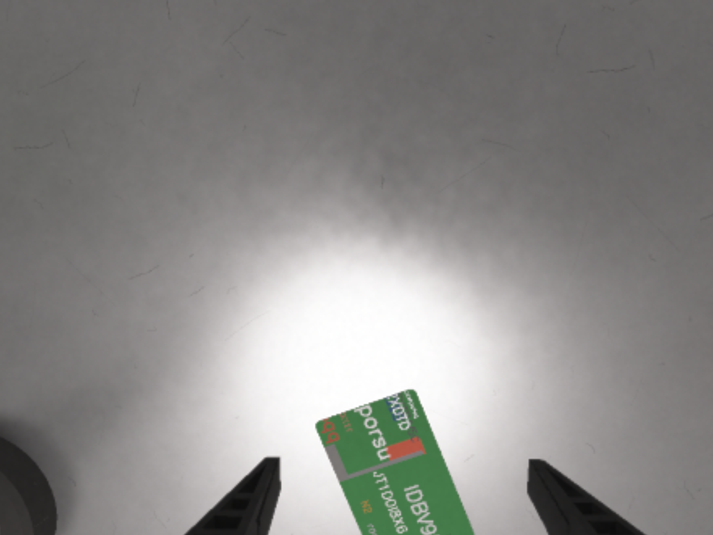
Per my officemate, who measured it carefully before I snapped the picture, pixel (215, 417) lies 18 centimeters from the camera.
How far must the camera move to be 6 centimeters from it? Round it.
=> 12 centimeters
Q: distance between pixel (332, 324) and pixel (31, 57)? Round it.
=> 14 centimeters
